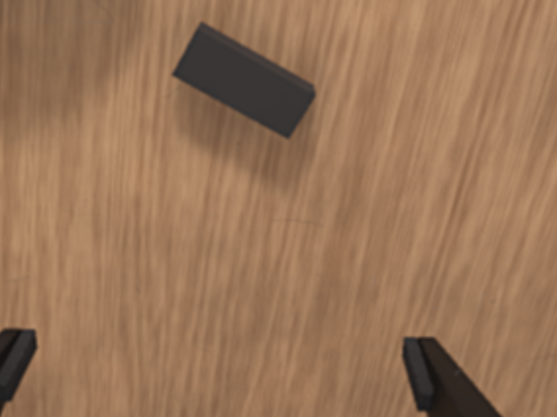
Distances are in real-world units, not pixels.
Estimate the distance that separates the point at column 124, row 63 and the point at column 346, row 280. 16.2 cm
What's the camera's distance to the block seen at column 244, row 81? 29.3 cm
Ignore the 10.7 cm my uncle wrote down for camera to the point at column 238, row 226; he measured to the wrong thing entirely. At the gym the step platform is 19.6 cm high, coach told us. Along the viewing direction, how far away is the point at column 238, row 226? 34.6 cm
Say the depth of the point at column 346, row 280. 36 cm
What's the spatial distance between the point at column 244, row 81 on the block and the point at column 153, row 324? 15.5 cm
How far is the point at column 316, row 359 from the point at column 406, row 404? 6.1 cm
